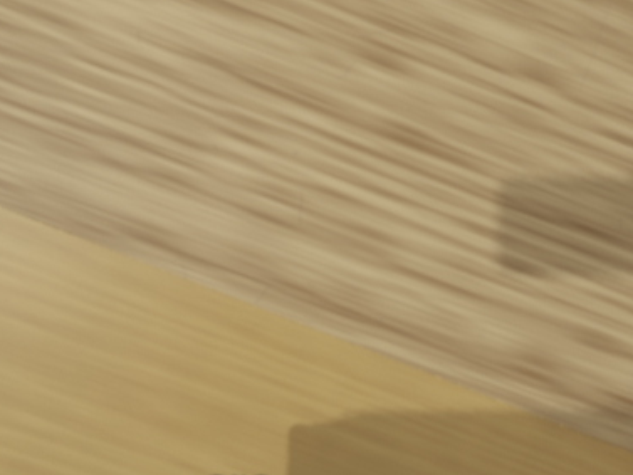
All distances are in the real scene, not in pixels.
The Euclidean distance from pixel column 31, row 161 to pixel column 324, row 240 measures 96 mm.
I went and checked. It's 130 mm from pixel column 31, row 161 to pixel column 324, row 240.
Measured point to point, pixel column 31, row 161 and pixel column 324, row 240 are 130 mm apart.
